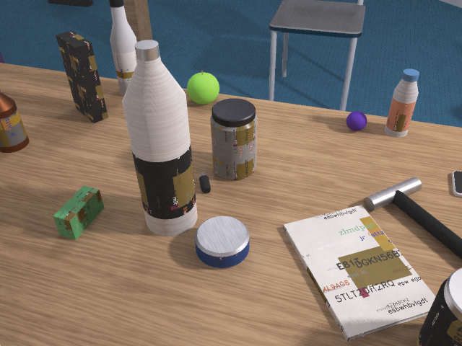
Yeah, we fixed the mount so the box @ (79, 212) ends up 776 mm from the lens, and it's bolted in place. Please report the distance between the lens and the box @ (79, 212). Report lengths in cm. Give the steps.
Distance = 77.6 cm (from the question)
No estimate is needed, so the answer is 77.6 cm.
